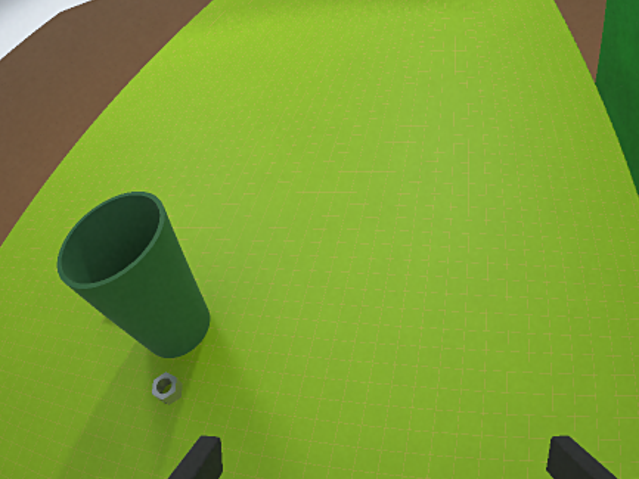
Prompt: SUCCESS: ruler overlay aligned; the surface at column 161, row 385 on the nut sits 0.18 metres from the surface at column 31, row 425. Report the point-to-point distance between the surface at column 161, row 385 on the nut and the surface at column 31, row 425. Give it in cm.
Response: 18

